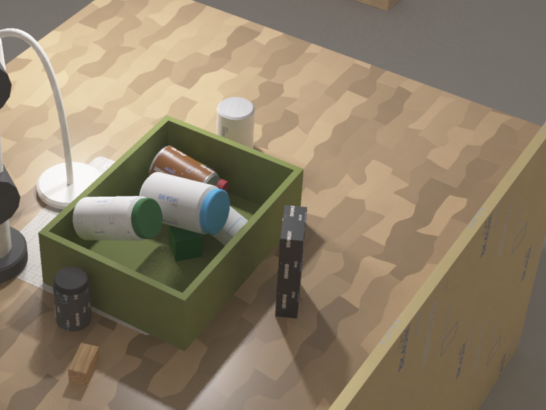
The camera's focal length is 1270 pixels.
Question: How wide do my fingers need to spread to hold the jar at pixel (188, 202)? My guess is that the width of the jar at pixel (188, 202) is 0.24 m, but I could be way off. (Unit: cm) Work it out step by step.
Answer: Distance from the camera ≈ 221.5 cm
Edges: (178, 227), (190, 180)
Span in pixels = sqrt((190 - 178)^2 + (227 - 180)^2) = 49 px
Real span = distance from the camera * span in pixels / focal length = 221.5 * 49 / 1270 = 8.5 cm
